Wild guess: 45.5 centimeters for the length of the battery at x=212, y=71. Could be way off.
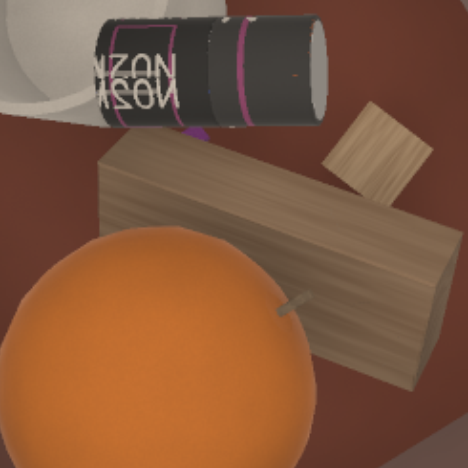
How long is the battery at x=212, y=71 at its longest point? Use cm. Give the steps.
Distance: about 28.1 cm
Opposite edges: (94, 73), (327, 69)
Size in pixels = sqrt((327 - 94)^2 + (73 - 69)^2) = 233 px
Focal length: about 1210 px
True size = distance * size in pixels / focal length = 28.1 * 233 / 1210 = 5.4 cm
